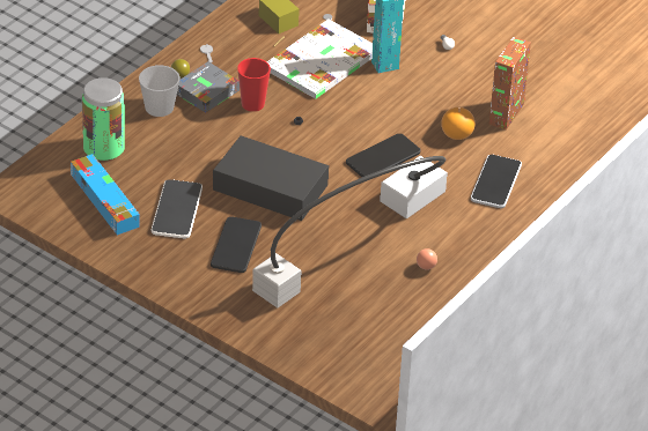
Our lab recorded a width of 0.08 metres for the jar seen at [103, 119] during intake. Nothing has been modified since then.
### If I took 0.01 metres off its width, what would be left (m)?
0.07 metres

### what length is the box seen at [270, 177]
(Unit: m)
~0.21 metres

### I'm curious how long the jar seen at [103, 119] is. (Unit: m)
~0.17 metres

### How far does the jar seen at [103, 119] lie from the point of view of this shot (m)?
~5.38 metres

